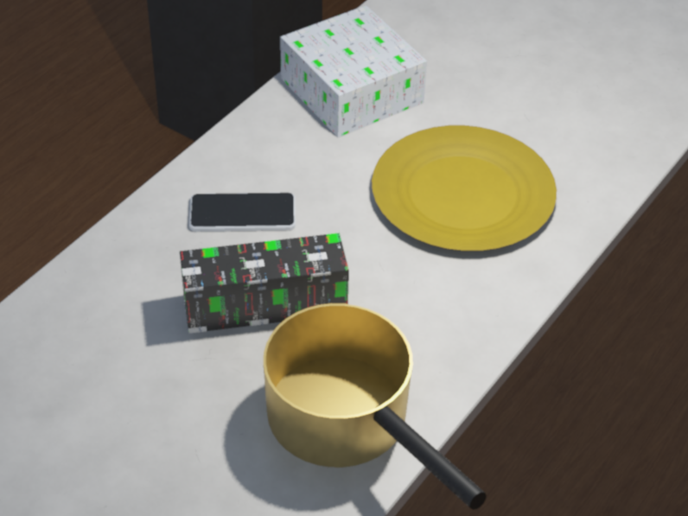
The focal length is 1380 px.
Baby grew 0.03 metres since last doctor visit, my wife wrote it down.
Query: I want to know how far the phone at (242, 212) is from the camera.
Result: Approx. 1.86 metres.
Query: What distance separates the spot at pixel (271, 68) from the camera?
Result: Approx. 3.17 metres.
